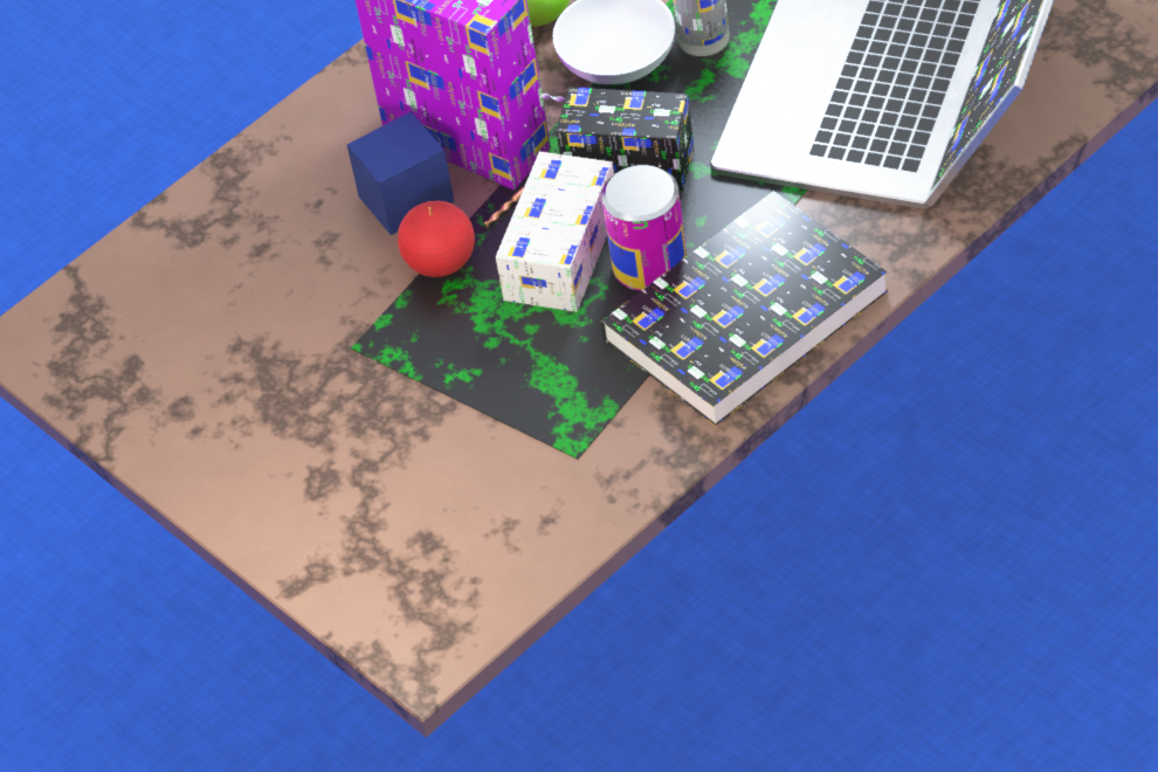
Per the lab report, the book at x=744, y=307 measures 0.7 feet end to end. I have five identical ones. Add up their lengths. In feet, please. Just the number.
3.5
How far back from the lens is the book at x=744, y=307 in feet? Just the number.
10
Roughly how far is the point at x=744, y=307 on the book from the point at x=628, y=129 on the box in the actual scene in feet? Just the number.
0.7
